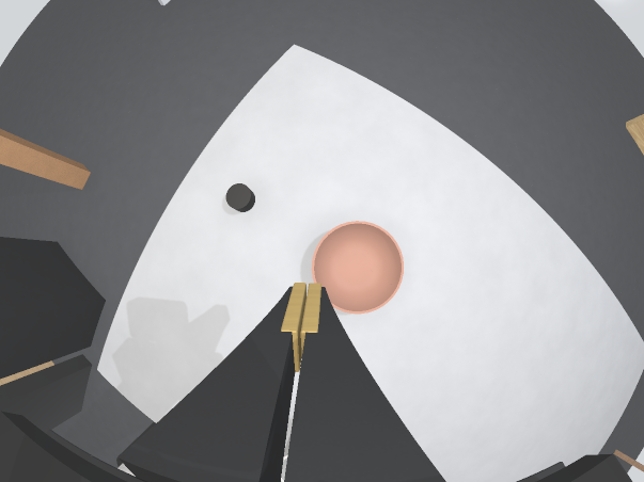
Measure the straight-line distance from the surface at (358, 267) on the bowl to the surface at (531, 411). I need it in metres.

Approx. 0.449 meters

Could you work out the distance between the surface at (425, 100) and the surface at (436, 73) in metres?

Approx. 0.19 meters

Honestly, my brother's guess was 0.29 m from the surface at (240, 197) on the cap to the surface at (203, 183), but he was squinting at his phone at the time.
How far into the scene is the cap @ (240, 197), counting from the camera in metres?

Approx. 0.334 meters

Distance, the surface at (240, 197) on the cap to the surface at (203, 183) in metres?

Approx. 0.077 meters

